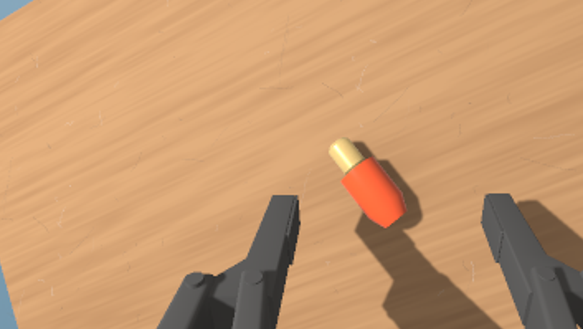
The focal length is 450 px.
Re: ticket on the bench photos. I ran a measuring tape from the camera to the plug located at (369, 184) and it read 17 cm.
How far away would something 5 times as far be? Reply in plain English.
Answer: That would be 85 cm.
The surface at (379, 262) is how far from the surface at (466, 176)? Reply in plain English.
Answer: Straight line: 5 cm.
